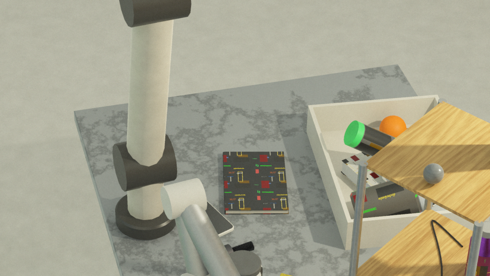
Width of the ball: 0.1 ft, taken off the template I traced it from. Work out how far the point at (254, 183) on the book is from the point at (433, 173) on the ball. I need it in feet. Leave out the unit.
2.5
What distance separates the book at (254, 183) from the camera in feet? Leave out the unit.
9
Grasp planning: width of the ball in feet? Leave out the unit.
0.1
